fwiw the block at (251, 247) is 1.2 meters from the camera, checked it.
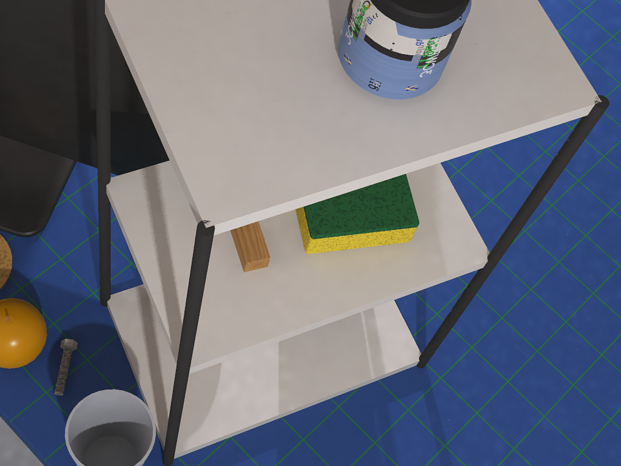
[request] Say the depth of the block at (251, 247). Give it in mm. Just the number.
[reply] 1200
